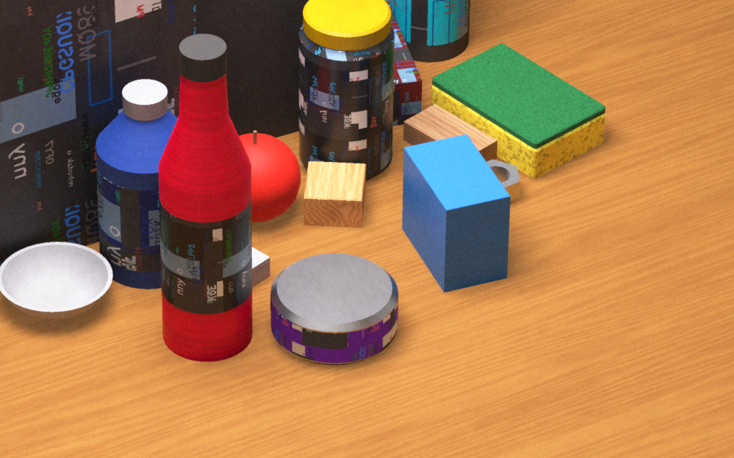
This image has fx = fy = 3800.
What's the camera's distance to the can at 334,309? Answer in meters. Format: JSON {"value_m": 2.51}
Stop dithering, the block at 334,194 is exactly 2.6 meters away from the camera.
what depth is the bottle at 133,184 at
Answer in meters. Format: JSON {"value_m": 2.5}
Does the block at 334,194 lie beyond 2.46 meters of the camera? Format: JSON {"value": true}
